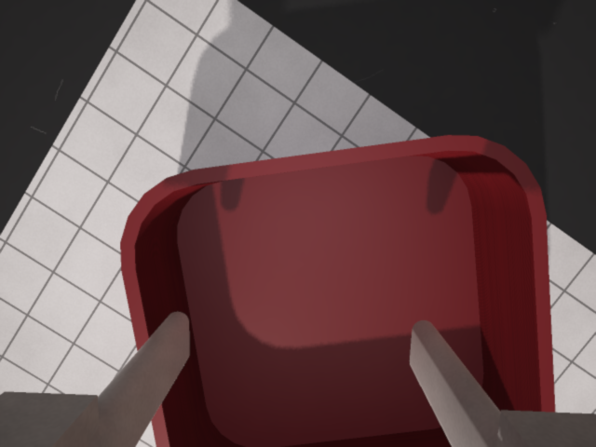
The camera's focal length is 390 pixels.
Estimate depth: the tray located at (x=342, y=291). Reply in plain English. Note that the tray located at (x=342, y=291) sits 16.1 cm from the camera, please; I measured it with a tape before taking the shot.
16.1 cm.
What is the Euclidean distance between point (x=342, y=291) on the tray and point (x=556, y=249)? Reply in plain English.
Straight line: 9.1 cm.
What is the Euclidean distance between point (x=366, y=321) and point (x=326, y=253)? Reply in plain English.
It comes to 3.4 cm.
